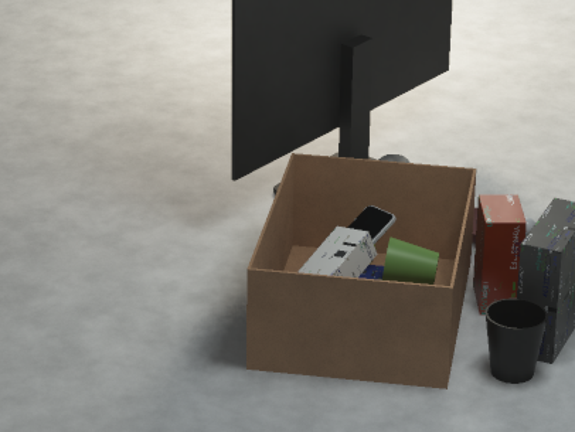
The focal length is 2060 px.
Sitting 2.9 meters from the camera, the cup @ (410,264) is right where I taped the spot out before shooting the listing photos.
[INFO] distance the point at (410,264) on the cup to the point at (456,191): 0.24 meters
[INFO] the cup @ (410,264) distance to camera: 2.9 meters
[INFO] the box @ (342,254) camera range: 2.87 meters
